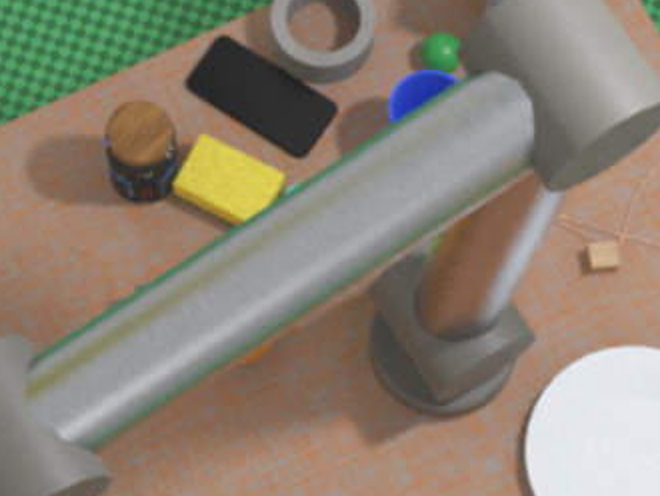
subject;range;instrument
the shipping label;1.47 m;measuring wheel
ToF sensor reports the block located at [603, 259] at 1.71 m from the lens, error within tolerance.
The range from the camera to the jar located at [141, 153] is 1.64 m.
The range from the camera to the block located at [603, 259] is 1.71 m.
